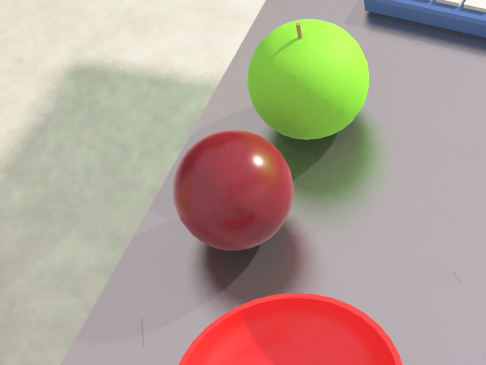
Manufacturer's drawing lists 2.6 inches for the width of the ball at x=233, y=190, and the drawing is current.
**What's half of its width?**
1.3 inches

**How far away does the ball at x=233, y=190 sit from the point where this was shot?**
23.3 inches

